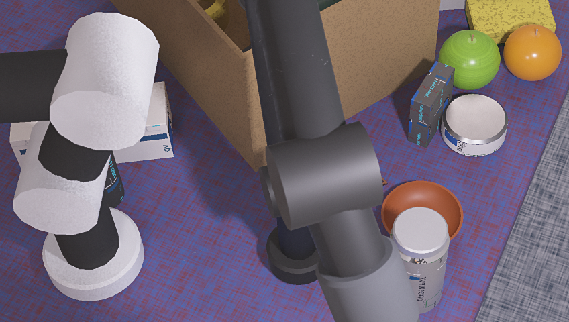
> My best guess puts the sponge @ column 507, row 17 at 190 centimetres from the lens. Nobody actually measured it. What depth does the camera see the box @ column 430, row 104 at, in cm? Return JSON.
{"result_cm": 129.7}
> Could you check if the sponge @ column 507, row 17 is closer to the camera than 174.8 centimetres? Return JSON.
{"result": true}
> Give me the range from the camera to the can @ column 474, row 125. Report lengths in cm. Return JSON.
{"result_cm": 133.9}
